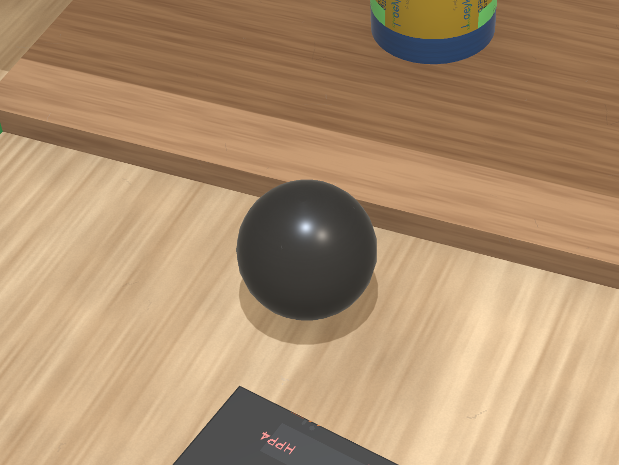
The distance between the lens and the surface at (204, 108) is 62.5 cm.
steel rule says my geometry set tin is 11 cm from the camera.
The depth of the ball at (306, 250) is 50.7 cm.
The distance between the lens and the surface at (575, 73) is 62.9 cm.
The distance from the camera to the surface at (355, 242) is 51.5 cm.
